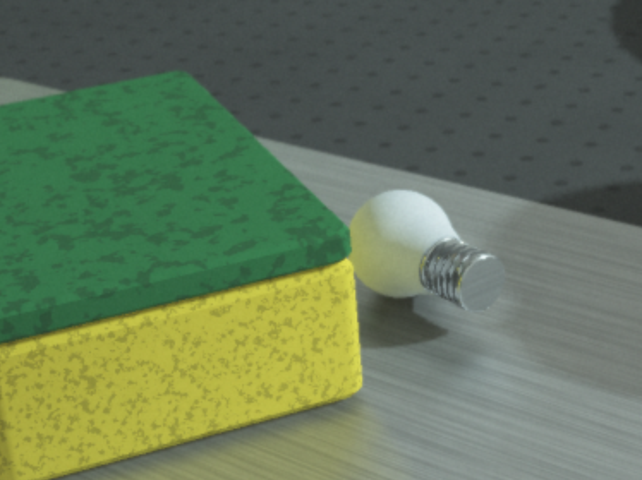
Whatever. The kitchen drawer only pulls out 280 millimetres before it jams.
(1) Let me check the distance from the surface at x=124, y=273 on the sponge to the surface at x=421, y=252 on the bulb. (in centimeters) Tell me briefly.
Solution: Just about 6.7 centimeters.
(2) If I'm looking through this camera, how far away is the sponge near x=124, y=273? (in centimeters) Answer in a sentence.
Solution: It's roughly 25.8 centimeters from the lens.
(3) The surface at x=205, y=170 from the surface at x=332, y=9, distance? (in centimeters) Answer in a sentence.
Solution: It comes to 22.8 centimeters.
